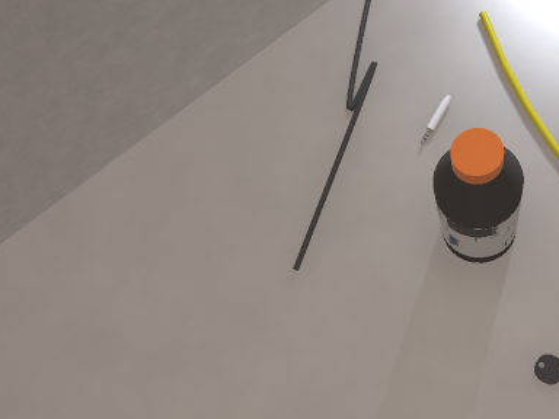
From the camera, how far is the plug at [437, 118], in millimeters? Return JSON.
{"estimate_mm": 523}
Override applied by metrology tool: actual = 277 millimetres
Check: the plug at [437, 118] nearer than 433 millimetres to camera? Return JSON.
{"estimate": true}
